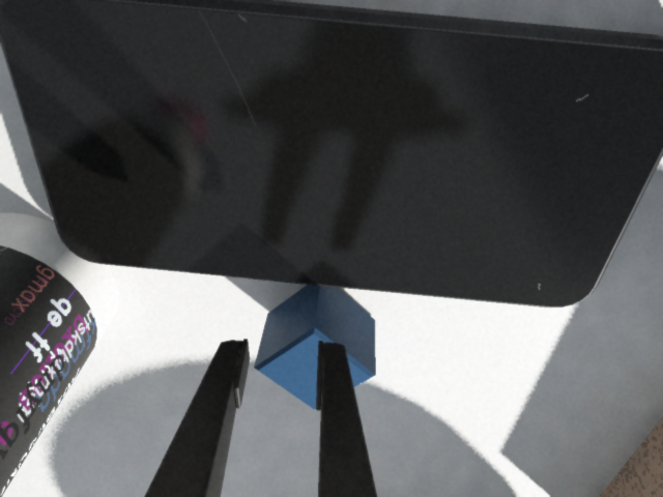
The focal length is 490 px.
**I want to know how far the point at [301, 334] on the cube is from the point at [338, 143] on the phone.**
Around 5 centimetres

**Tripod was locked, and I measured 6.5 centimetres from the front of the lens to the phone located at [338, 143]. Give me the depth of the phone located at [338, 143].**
6.5 centimetres

